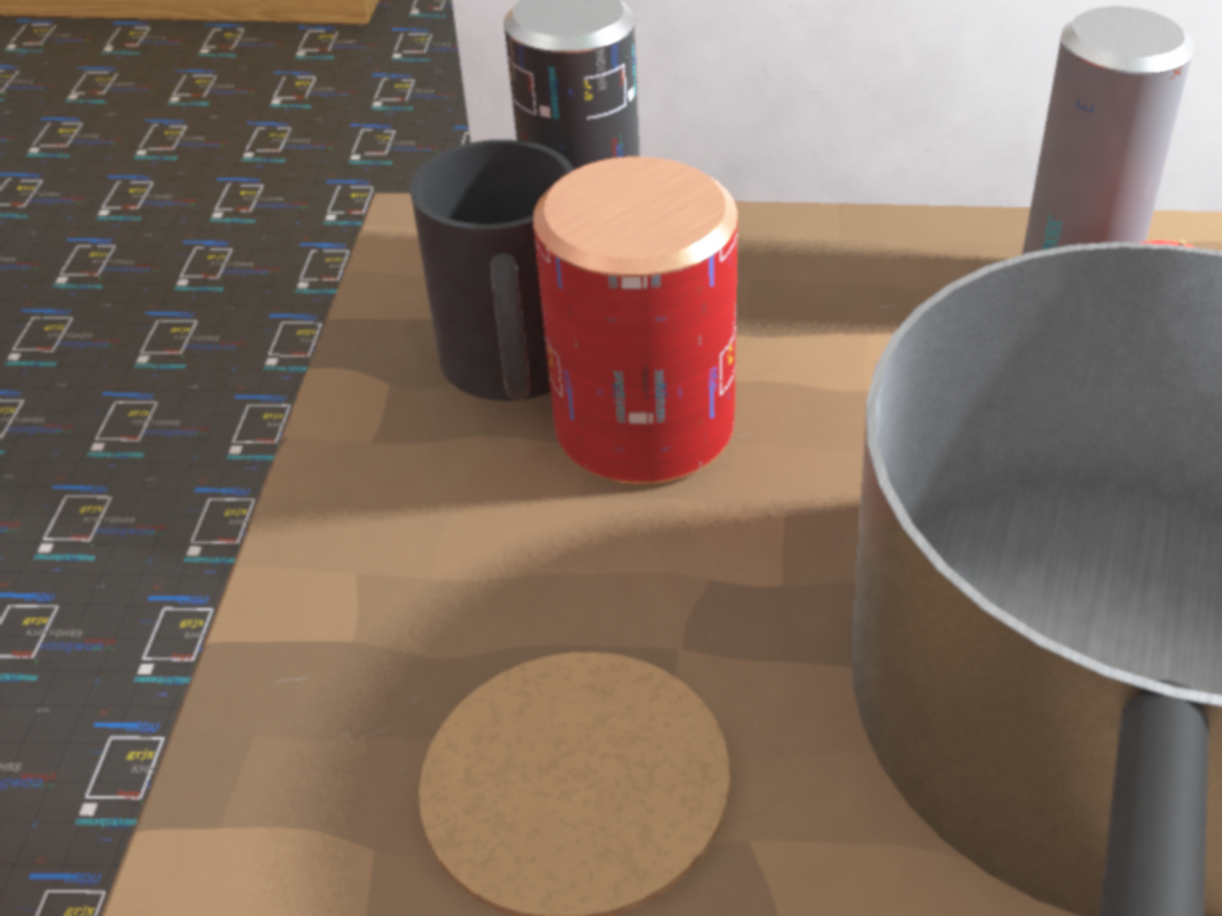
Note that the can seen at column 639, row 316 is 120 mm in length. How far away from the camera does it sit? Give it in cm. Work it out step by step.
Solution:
True span = 12.0 cm, as given
Edges: (635, 158), (635, 483)
Span in pixels = 483 - 158 = 325 px
Focal length ~ 1410 px
Depth = focal length * true span / span in pixels = 1410 * 12.0 / 325 = 52.1 cm
